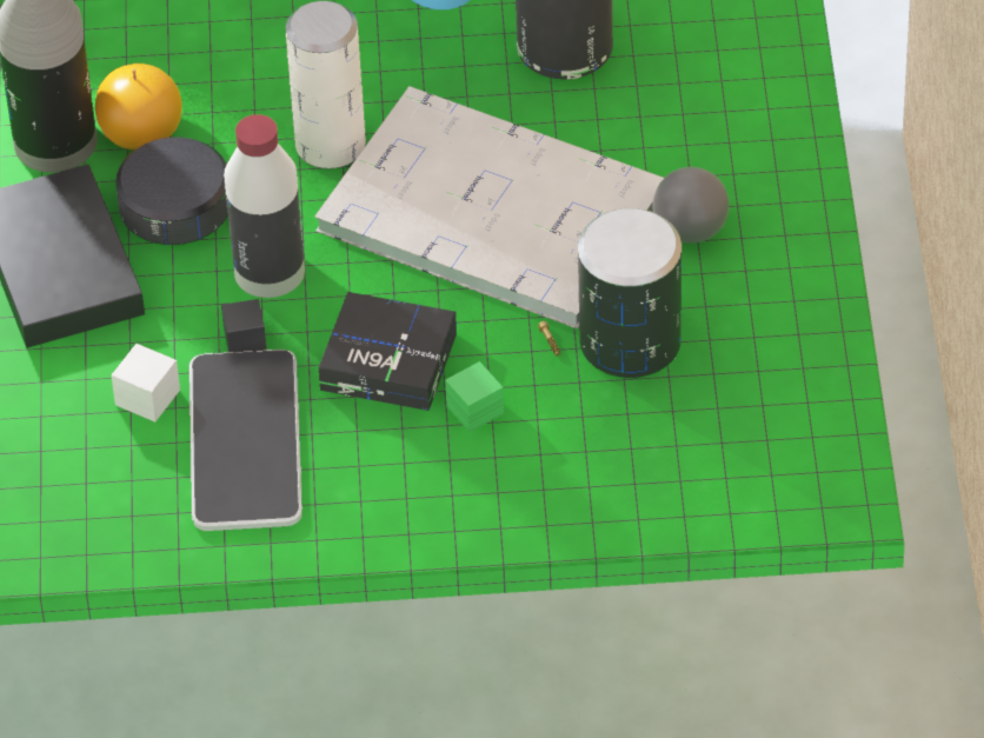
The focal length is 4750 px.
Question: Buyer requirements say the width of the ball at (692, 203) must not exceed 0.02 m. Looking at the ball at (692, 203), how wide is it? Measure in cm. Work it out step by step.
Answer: Distance from the camera ≈ 349.8 cm
Edge pixels: (666, 175), (719, 230)
Size in pixels = √((719 − 666)² + (230 − 175)²) = 76 px
Physical size = distance from the camera × size in pixels ÷ focal length = 349.8 × 76 ÷ 4750 = 5.6 cm
